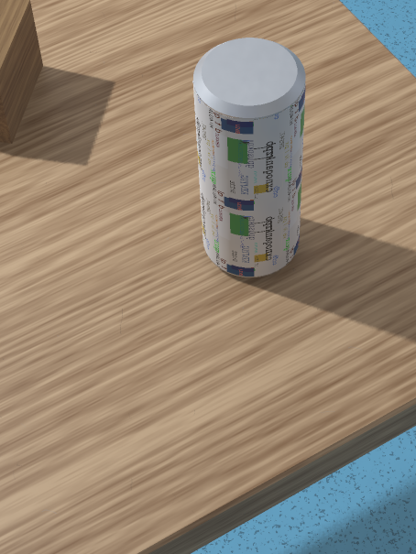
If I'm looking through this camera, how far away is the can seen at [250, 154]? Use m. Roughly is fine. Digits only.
0.56
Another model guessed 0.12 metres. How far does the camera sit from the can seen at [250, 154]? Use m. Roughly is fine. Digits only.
0.56
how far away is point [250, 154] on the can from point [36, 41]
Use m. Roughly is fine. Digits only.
0.23
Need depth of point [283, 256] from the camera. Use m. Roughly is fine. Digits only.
0.64
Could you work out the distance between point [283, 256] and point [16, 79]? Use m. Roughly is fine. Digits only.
0.2
